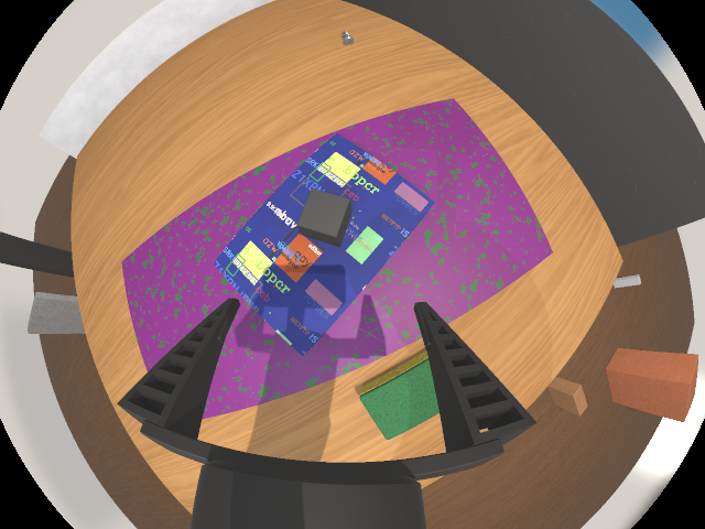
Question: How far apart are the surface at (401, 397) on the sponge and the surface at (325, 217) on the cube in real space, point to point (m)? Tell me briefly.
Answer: About 0.18 m, straight-line.

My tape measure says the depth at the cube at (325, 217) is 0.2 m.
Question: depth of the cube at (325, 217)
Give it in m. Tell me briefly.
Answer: 0.2 m.

